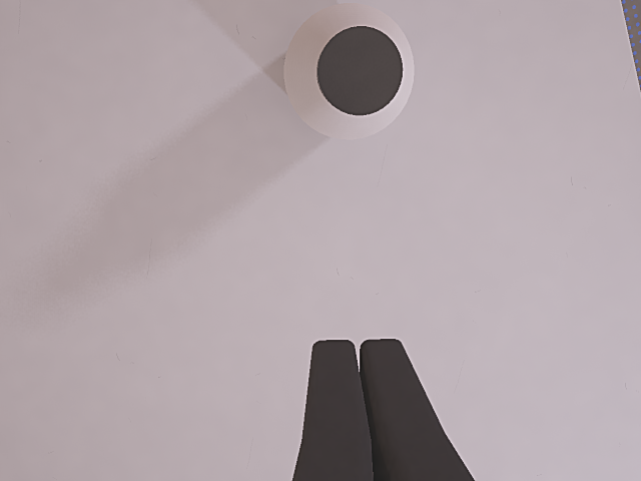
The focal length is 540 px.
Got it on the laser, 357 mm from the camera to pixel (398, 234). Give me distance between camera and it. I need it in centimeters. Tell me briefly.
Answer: From what you told me, 35.7 cm.
